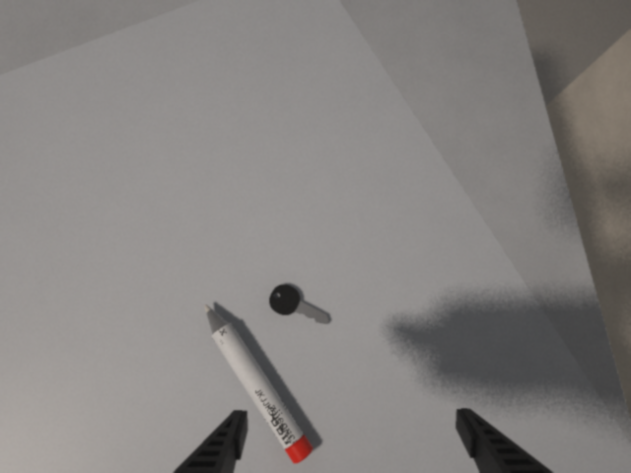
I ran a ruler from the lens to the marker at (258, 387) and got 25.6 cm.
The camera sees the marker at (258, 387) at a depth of 25.6 cm.
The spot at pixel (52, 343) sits 26.4 cm from the camera.
